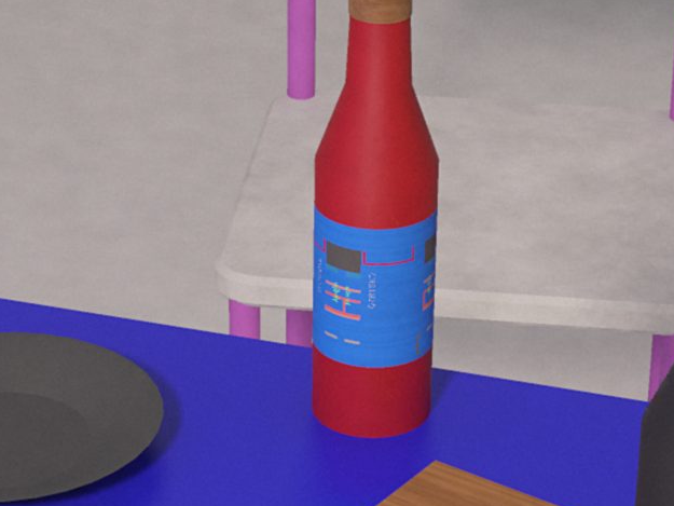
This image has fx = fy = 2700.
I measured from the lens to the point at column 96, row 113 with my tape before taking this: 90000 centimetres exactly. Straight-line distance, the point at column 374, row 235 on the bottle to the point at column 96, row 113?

About 251 centimetres

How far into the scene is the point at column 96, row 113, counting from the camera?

Roughly 376 centimetres. The 90000 centimetres figure must have the wrong number or unit.

